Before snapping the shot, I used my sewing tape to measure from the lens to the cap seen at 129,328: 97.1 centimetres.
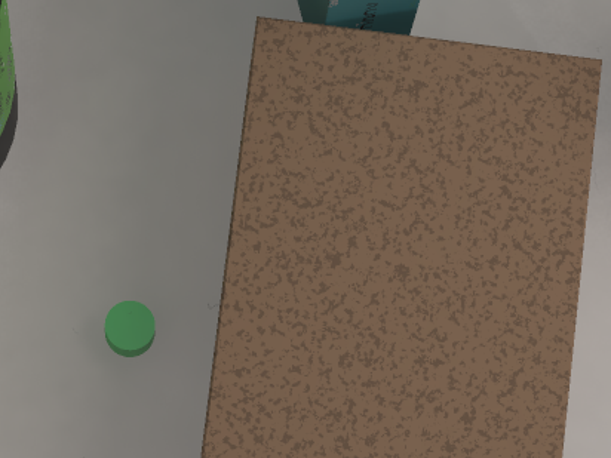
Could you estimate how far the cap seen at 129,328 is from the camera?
97.1 centimetres
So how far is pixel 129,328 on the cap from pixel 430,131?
10.3 centimetres
